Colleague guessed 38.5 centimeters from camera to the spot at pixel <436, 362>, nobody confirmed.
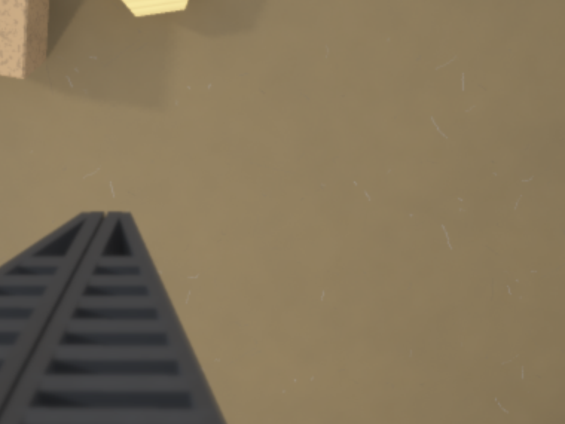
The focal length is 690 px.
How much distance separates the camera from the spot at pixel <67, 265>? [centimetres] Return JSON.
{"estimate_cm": 10.5}
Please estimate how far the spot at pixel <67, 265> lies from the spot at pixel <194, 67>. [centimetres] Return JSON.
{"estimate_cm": 18.9}
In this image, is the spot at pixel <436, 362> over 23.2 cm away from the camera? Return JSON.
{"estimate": true}
